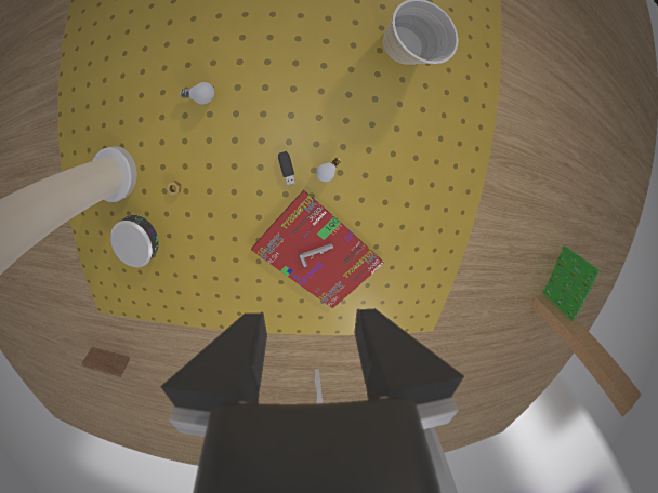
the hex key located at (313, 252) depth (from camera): 405 mm.
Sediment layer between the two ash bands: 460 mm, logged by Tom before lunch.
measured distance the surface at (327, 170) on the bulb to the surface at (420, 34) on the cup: 254 mm.
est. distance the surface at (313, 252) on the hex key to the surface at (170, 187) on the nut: 242 mm.
